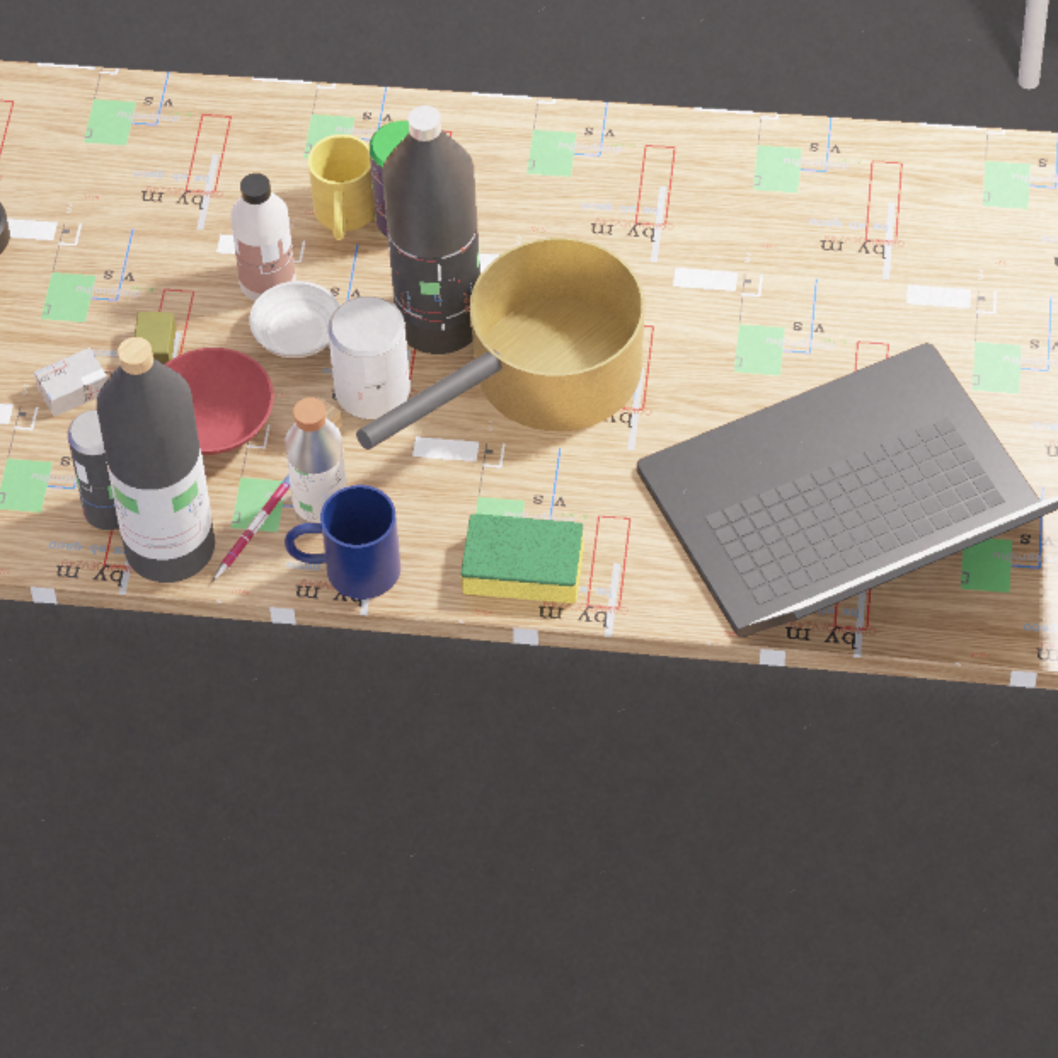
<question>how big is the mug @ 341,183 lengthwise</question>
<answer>0.1 meters</answer>
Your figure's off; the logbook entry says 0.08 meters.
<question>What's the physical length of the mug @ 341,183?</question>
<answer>0.08 meters</answer>
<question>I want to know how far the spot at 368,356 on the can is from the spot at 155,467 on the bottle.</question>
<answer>0.22 meters</answer>
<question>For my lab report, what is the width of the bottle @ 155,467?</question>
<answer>0.07 meters</answer>
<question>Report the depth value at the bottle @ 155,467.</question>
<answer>2.86 meters</answer>
